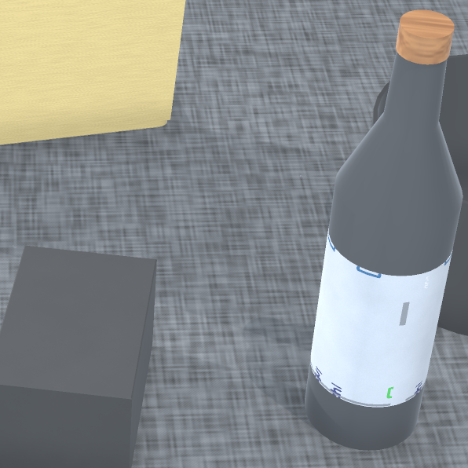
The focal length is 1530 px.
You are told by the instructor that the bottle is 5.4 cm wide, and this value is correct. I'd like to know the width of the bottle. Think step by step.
True size = 5.4 cm, as given
No estimate is needed, so the answer is 5.4 cm.
